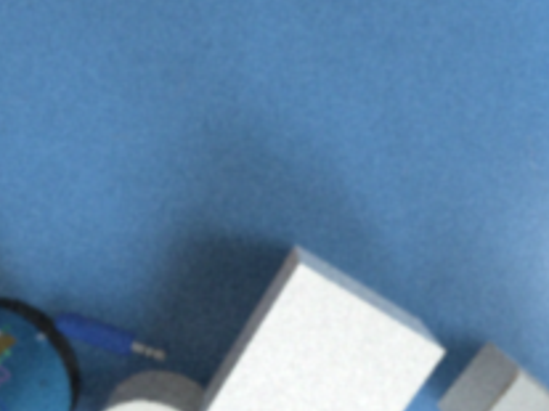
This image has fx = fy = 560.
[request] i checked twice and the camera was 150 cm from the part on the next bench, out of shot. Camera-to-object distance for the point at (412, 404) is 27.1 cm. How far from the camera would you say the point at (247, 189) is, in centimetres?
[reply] 26.1 cm
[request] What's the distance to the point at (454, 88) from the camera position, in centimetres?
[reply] 25.6 cm
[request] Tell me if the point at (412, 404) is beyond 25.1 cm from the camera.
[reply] Yep
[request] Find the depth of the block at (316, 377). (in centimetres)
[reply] 22.3 cm
